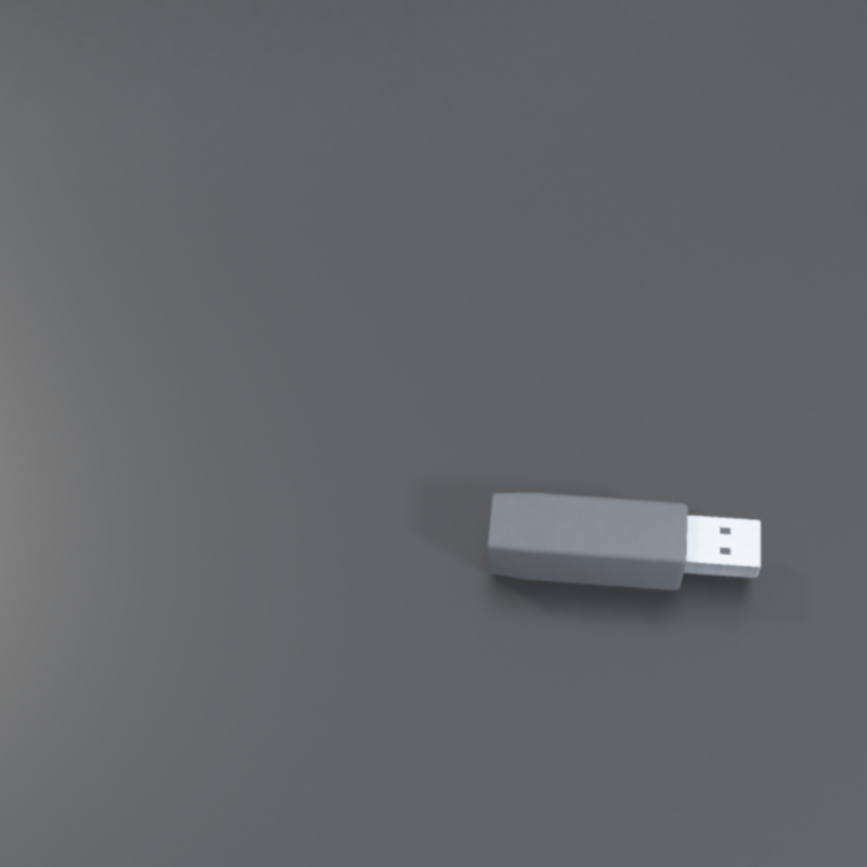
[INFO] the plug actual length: 43 millimeters.
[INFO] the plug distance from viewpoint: 227 millimeters.
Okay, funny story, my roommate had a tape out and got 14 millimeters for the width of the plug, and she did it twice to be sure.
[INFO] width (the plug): 14 millimeters.
